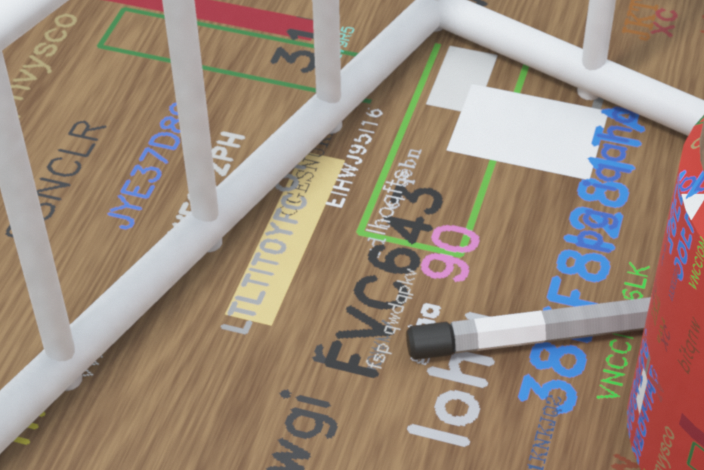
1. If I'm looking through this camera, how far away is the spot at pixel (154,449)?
About 32.9 cm.
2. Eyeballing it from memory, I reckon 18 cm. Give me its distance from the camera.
Somewhere near 32.9 cm.
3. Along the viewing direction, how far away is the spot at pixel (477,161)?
38.8 cm or so.
